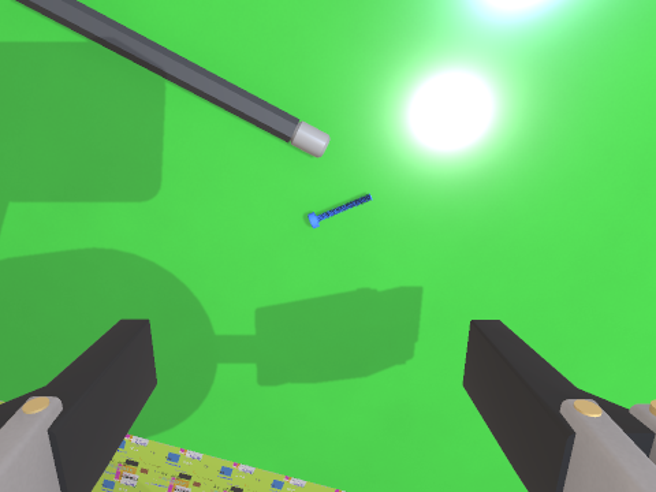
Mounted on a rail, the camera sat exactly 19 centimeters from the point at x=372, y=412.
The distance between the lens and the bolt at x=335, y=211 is 15.5 centimeters.
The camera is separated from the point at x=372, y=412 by 19 centimeters.
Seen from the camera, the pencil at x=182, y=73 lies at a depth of 13.3 centimeters.
